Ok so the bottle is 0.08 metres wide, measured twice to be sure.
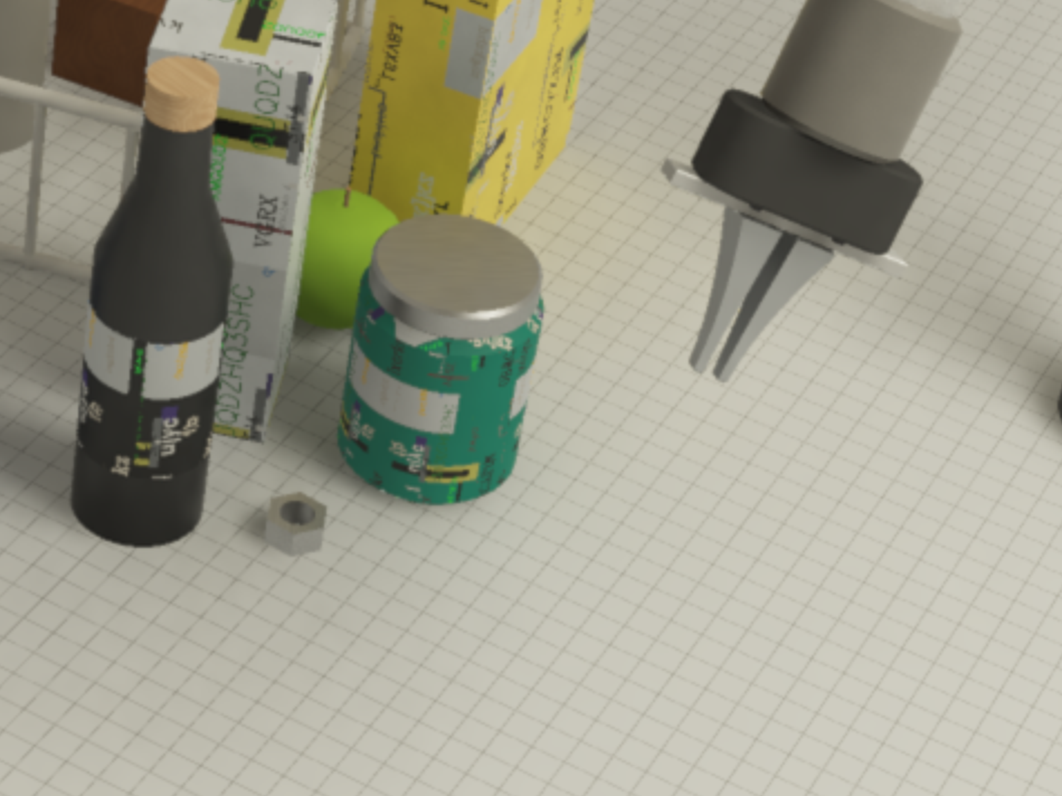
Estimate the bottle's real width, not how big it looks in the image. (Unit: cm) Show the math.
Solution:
Actual span ≈ 8.0 cm (as stated)
No estimate is needed, so the answer is 8.0 cm.
